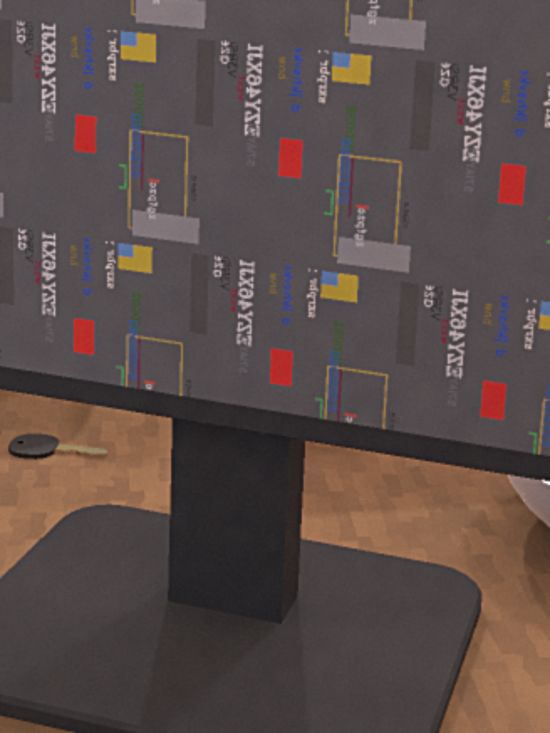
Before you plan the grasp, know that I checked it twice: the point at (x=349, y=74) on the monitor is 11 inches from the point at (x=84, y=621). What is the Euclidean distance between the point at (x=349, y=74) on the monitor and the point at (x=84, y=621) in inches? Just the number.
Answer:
11
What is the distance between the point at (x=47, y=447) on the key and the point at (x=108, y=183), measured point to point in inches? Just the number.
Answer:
11
